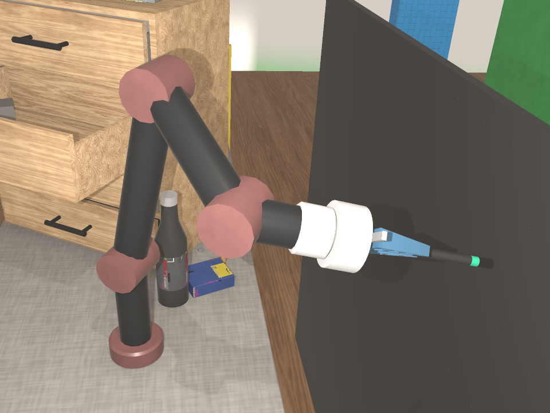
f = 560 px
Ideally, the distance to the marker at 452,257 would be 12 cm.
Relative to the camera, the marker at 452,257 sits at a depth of 70 cm.
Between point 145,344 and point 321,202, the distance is 98 cm.
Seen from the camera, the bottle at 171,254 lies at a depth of 101 cm.
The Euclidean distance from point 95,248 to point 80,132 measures 26 cm.
